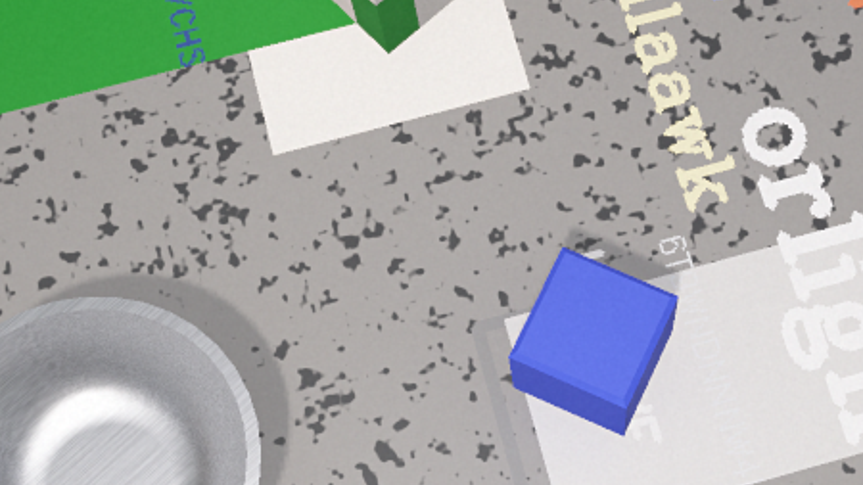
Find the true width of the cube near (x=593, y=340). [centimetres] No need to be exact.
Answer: 3 cm
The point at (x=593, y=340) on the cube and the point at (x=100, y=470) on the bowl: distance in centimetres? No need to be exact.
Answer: About 12 cm apart.
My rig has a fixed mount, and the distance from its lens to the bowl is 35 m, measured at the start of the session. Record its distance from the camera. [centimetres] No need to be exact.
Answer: About 35 cm, going by the photo. Is 35 m a typo?
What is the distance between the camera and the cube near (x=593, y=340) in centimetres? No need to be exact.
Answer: It's roughly 34 cm from the lens.
